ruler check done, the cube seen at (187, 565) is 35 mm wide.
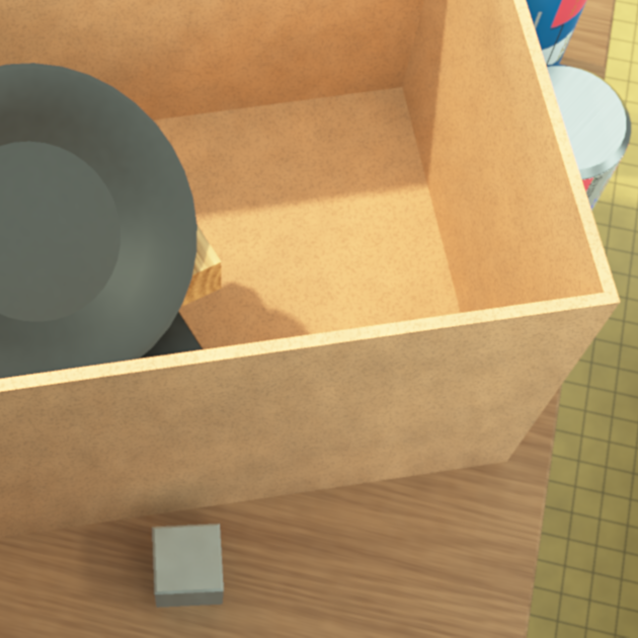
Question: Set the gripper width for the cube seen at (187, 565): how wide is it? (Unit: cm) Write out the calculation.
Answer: Actual span = 3.5 cm (given)
There's nothing to calculate: the width is 3.5 cm.
